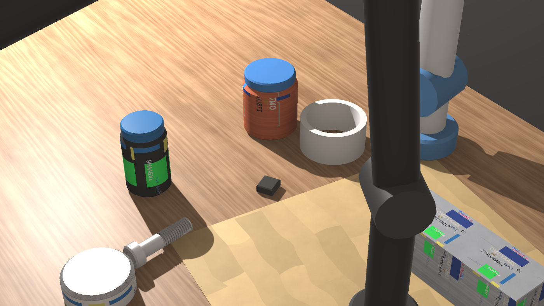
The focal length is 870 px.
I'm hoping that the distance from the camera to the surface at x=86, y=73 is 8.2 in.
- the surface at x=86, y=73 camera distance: 55.2 in
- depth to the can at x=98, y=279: 38.7 in
